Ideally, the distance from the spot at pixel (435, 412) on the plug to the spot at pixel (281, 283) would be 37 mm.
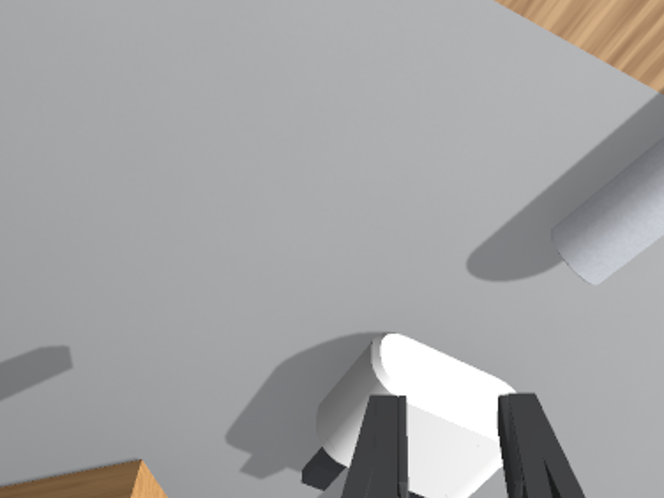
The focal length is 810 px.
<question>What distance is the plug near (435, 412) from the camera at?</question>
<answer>approx. 171 mm</answer>
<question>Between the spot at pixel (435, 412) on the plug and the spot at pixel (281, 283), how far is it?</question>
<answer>approx. 43 mm</answer>
